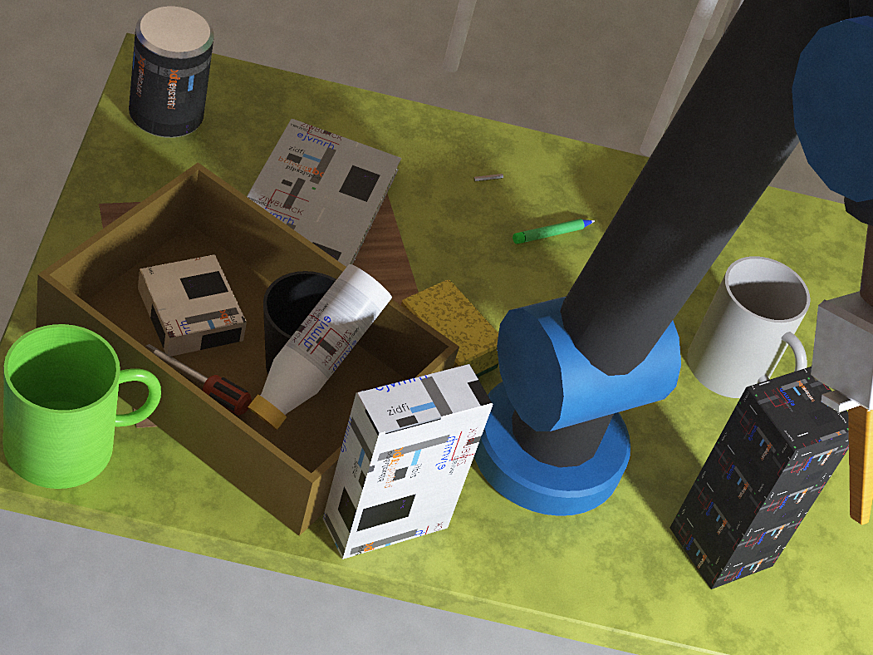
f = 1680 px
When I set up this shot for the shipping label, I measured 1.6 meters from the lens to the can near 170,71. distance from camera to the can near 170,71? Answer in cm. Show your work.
Depth = 160.0 cm, as given
So the depth is 160.0 cm.
